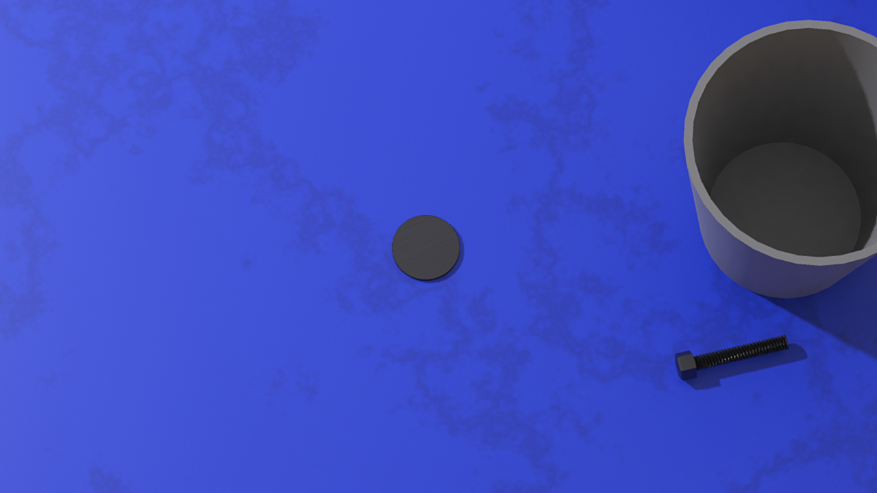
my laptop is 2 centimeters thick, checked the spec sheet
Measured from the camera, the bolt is 102 centimeters away.
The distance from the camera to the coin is 103 centimeters.
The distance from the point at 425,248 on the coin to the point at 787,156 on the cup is 14 centimeters.
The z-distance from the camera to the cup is 104 centimeters.
